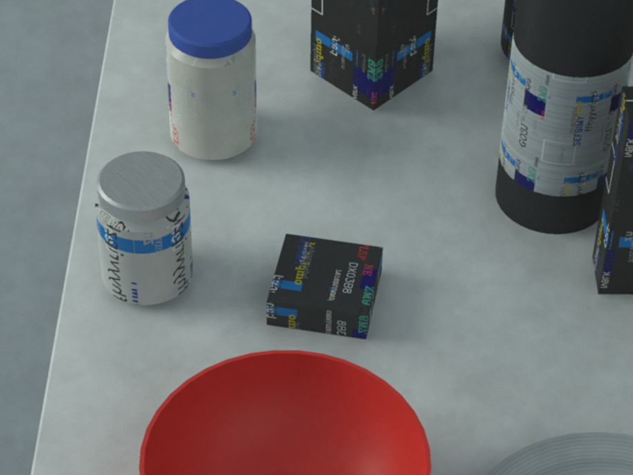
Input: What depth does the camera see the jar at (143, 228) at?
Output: approximately 1268 millimetres
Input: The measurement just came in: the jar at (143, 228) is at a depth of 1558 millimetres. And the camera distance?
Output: 1558 millimetres
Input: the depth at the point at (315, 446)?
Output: approximately 1502 millimetres
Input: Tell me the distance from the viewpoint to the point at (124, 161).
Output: approximately 1585 millimetres
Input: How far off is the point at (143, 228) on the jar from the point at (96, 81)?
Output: approximately 2081 millimetres
